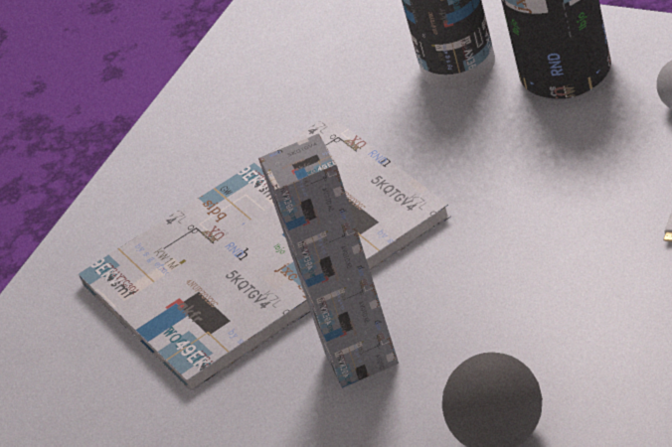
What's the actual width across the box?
0.05m
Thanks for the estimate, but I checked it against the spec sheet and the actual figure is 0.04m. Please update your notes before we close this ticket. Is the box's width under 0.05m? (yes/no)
Yes
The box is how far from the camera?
1.27m
